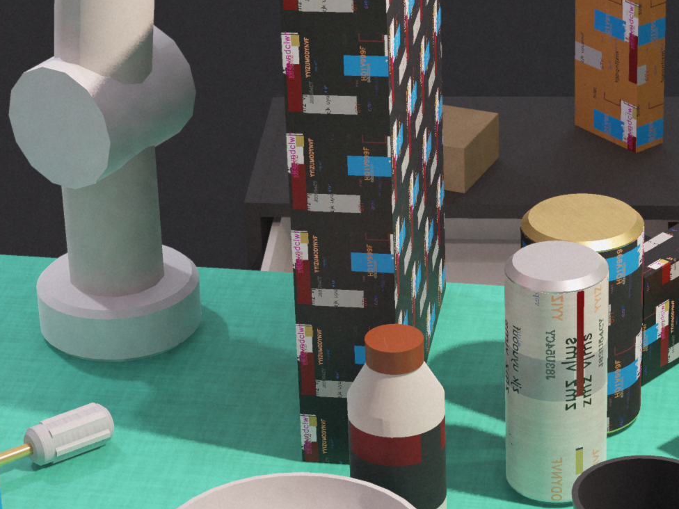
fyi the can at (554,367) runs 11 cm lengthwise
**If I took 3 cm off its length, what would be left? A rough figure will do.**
8 cm

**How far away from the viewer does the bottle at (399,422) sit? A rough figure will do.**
about 104 cm

